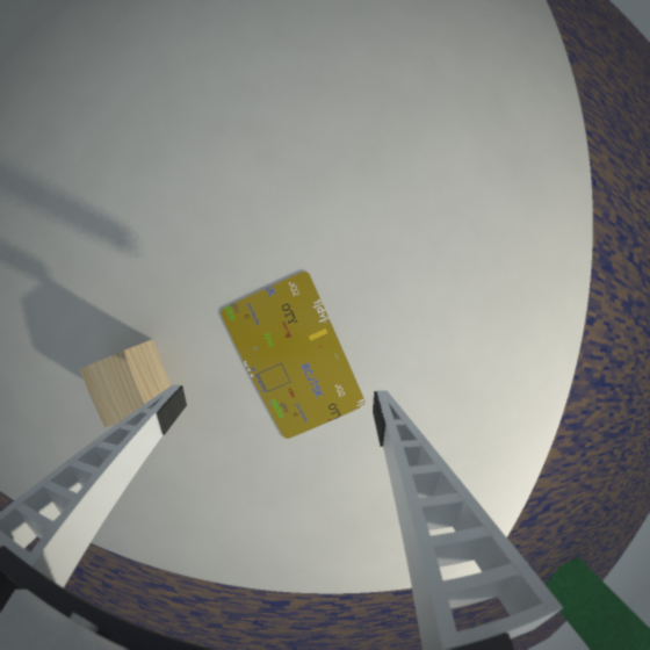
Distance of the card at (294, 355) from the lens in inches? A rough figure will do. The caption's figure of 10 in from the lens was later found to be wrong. ~7 in
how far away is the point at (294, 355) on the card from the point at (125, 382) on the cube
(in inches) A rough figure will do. ~4 in
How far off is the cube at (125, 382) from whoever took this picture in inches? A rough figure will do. ~5 in
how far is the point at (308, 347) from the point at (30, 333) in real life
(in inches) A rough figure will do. ~8 in
